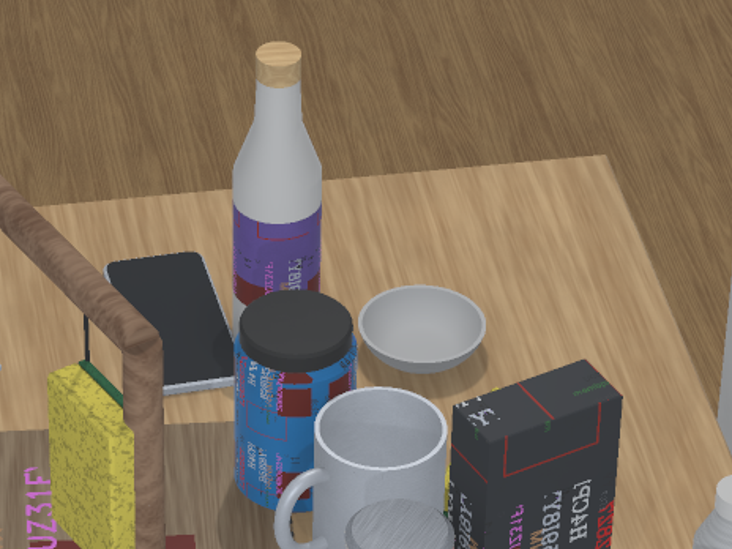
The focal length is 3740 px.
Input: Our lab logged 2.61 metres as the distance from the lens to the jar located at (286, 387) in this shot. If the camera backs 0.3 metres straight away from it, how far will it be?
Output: 2.91 metres
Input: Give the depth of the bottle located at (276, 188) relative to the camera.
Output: 2.74 metres
